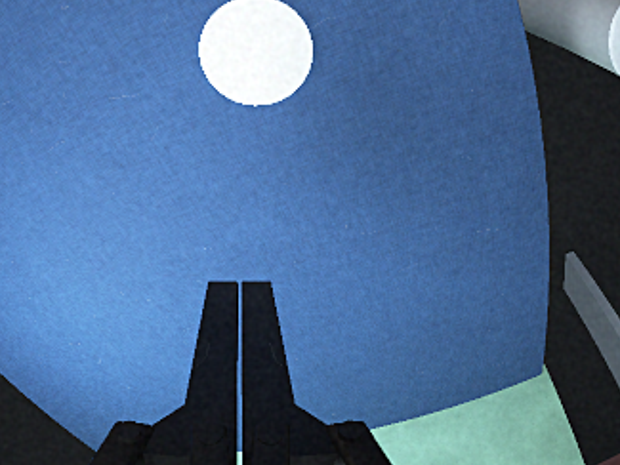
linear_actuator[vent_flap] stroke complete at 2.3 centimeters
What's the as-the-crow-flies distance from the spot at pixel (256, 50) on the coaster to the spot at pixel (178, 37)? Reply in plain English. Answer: Straight-line distance, the spot at pixel (256, 50) on the coaster to the spot at pixel (178, 37): 6.9 centimeters.
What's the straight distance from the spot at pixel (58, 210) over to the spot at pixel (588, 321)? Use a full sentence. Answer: Measured in 3D, the distance from the spot at pixel (58, 210) to the spot at pixel (588, 321) is 157.3 centimeters.
